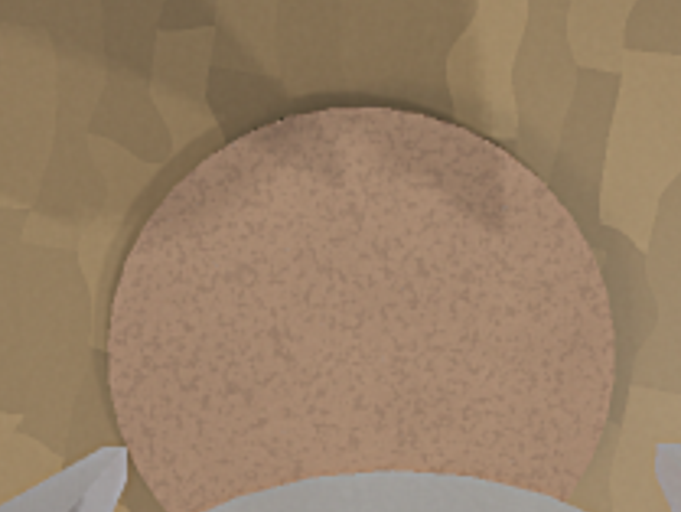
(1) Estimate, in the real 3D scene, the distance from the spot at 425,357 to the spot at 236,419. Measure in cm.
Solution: Around 3.8 cm.
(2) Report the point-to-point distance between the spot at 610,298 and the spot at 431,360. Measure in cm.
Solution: Around 3.6 cm.
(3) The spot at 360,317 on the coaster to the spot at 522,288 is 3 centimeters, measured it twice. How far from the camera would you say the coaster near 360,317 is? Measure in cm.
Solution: Around 18 cm.
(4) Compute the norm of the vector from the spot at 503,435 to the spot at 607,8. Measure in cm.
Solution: Around 8 cm.
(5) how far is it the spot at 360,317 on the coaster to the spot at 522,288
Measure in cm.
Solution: 3 cm.
